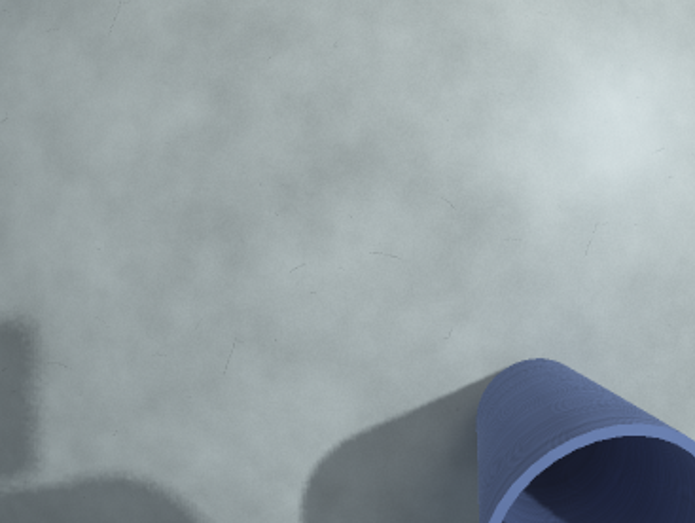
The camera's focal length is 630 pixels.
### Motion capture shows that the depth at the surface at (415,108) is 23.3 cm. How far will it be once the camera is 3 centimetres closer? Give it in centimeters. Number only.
20.3

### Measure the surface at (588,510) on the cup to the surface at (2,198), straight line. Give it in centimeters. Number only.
27.2

